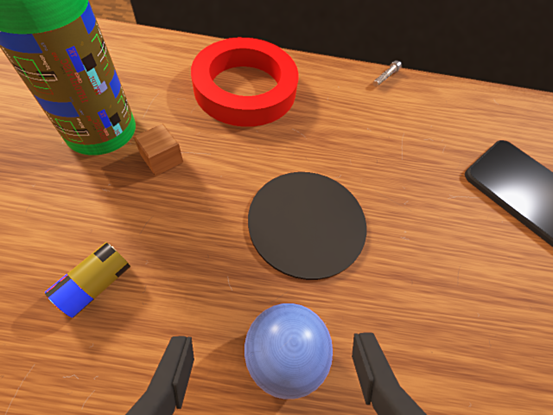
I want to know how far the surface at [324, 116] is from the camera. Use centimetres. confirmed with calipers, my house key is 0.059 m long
36.4 cm.
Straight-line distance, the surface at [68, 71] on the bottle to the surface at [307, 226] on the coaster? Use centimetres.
21.4 cm.
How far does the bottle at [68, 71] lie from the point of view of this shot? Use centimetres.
23.8 cm.
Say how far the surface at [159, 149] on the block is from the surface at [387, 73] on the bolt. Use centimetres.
27.8 cm.
